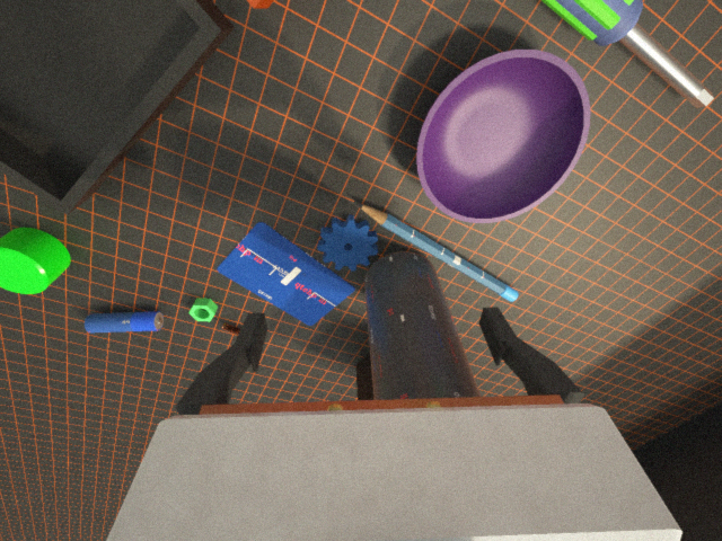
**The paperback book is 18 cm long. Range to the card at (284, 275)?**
It's 25.2 cm away.

